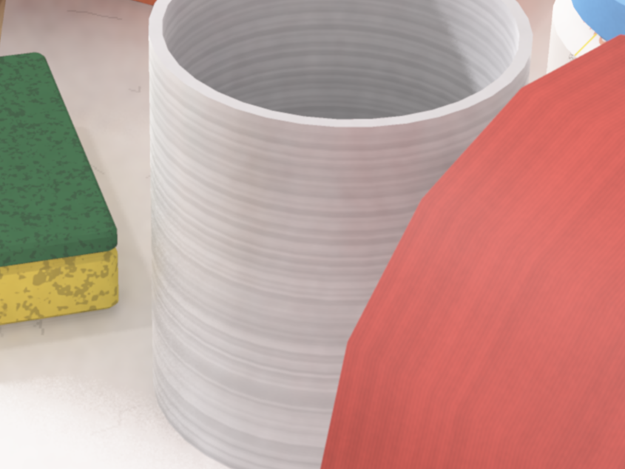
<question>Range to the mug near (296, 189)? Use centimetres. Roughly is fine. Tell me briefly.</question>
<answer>Depth: 47 centimetres.</answer>
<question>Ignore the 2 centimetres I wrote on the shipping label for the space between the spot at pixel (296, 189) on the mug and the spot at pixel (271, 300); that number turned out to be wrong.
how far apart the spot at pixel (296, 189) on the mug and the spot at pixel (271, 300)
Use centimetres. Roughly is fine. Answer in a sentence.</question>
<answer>My estimate is 3 centimetres.</answer>
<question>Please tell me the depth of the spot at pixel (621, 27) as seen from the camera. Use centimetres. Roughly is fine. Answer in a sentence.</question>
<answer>The spot at pixel (621, 27) sits about 51 centimetres away.</answer>
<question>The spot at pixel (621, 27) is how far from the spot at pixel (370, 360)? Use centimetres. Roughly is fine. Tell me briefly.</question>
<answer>About 21 centimetres apart.</answer>
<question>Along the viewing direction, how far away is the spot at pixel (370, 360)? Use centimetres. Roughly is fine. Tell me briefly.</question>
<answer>Roughly 33 centimetres.</answer>
